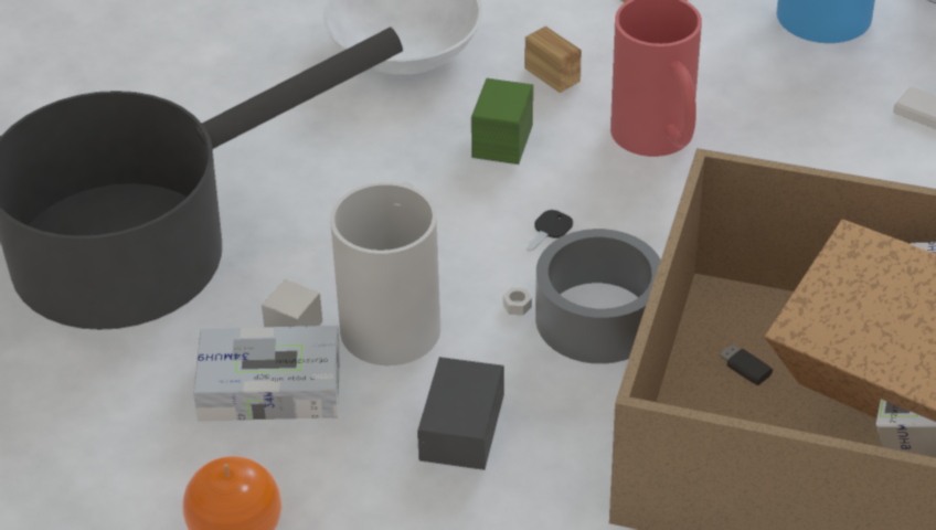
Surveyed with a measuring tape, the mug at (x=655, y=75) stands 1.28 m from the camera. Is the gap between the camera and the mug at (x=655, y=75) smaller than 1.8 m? yes
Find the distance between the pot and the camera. 1.31 m
